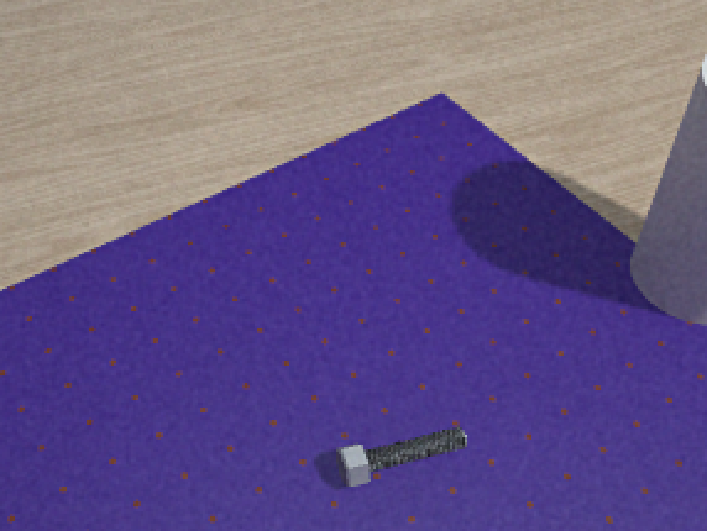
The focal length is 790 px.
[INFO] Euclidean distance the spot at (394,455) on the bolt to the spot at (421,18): 28.6 cm.
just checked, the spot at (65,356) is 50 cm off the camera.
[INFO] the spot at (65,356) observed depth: 50 cm.
